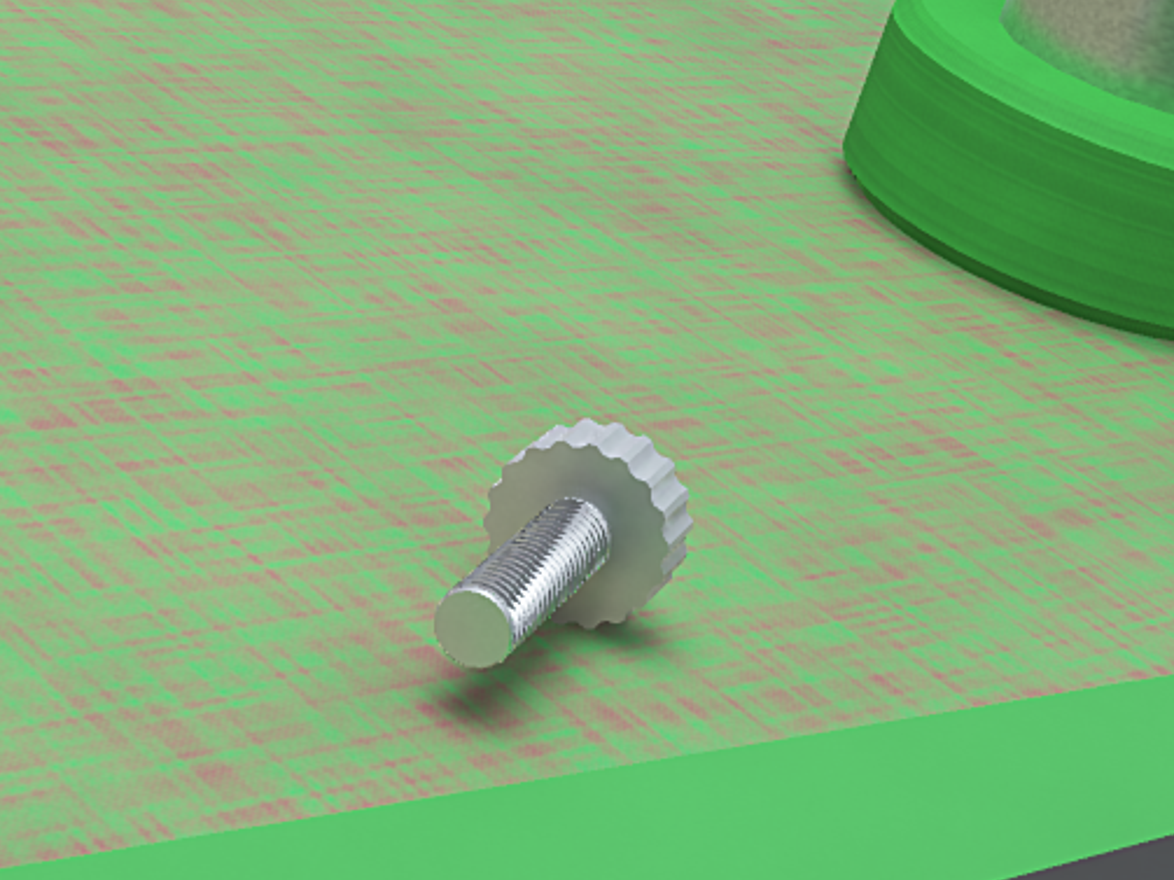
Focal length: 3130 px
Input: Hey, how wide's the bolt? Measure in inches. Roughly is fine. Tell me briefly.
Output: Edge to edge, the bolt spans 1 inch.
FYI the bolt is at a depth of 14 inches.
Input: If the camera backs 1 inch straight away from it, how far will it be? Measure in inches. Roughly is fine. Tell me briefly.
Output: That comes to 15 inches.
